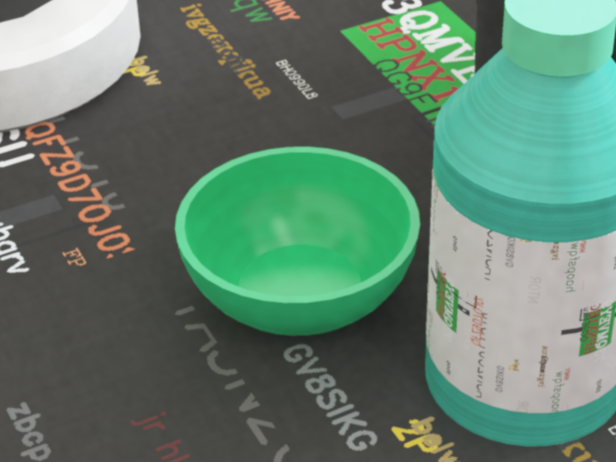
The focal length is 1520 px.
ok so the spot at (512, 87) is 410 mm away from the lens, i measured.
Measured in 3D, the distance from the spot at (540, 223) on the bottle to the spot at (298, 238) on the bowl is 144 mm.
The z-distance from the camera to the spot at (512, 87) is 410 mm.
